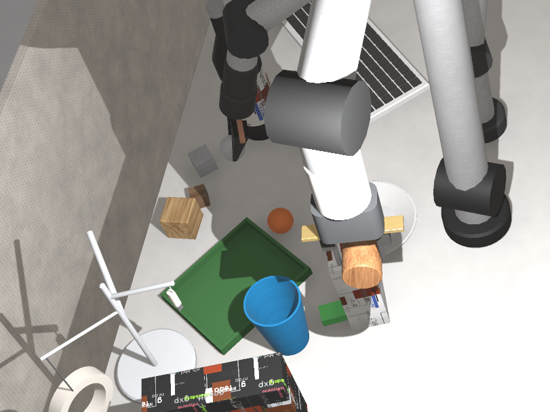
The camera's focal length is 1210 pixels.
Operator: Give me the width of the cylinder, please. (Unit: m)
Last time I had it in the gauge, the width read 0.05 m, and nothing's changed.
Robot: 0.05 m
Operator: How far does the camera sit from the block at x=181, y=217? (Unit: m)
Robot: 2.14 m
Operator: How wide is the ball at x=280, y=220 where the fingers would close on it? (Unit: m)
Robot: 0.04 m
